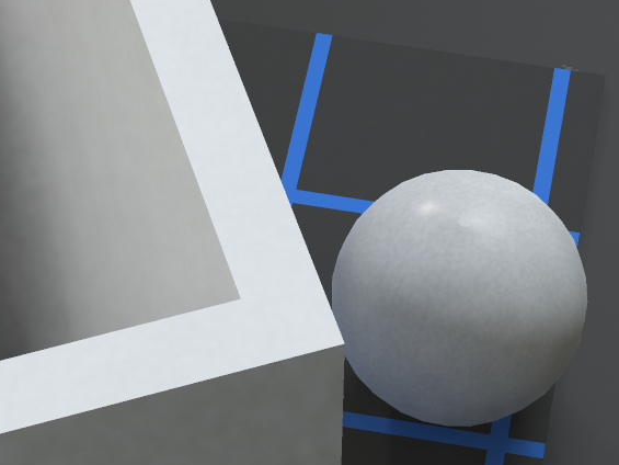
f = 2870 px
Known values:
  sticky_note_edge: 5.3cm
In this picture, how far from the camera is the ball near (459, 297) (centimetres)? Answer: It's 42.7cm away.
